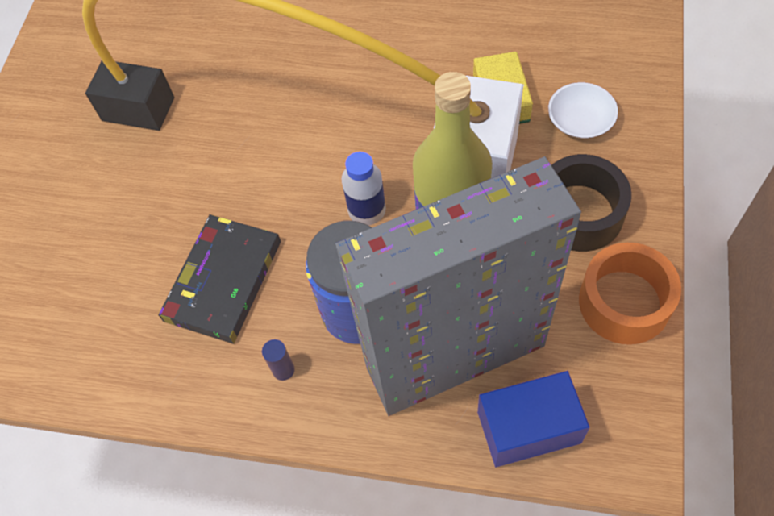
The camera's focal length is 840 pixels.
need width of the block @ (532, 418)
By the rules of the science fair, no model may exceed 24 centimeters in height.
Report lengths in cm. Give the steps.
Distance ≈ 81.9 cm
Edges: (483, 432), (580, 405)
Apparent size = √((580 − 483)² + (432 − 405)²) = 101 px
Actual size = distance × apparent size / focal length = 81.9 × 101 / 840 = 9.8 cm
